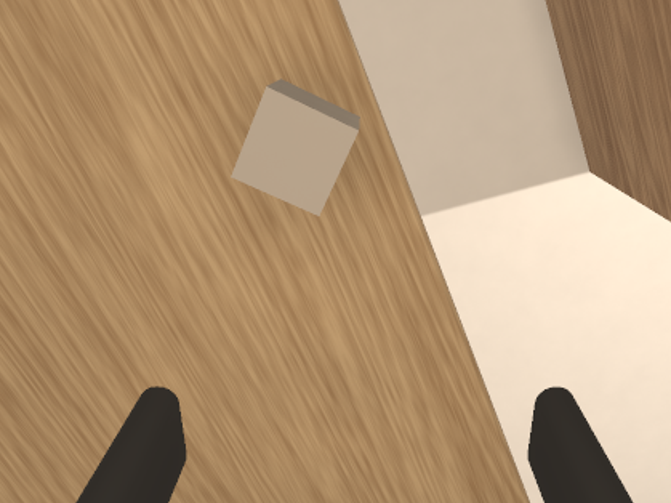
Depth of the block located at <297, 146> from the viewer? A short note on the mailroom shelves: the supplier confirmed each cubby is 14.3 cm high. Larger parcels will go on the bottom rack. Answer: about 22.1 cm
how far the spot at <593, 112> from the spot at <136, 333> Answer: about 83.6 cm
